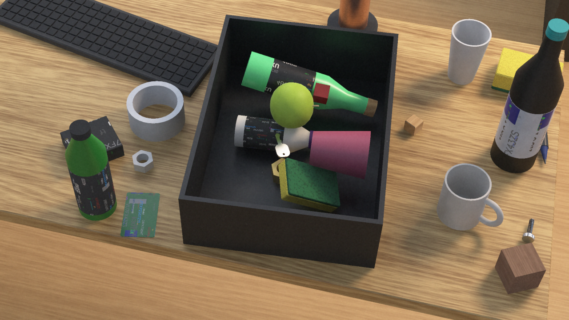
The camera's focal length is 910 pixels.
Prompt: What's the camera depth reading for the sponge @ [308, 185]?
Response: 1.42 m

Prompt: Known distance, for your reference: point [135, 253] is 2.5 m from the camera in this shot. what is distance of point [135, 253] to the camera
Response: 2.5 m

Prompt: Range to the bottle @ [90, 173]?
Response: 1.46 m

